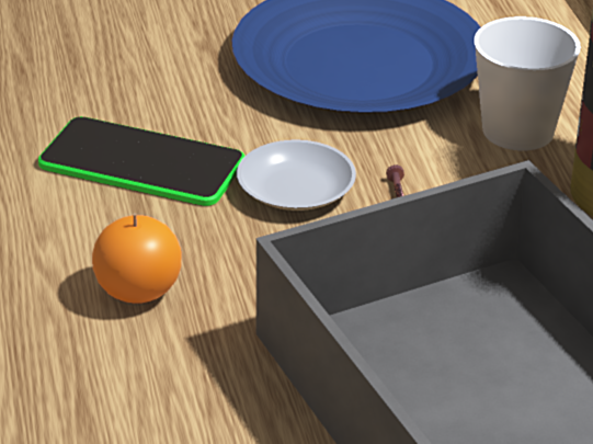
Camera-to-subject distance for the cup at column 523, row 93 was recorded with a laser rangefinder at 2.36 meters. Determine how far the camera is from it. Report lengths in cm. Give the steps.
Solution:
Depth ≈ 236.0 cm (as stated)
Answer: 236.0 cm
